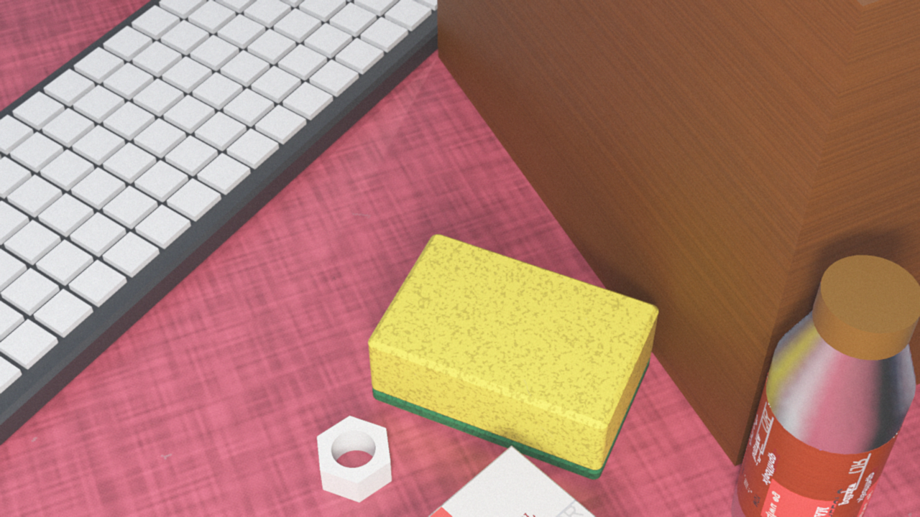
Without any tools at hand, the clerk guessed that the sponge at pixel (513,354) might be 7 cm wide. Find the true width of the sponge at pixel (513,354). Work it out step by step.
Depth: about 53.2 cm
Opposite edges: (477, 436), (540, 267)
Size in pixels = sqrt((540 - 477)^2 + (436 - 267)^2) = 180 px
Focal length: about 1390 px
Actual size = depth * size in pixels / focal length = 53.2 * 180 / 1390 = 6.9 cm
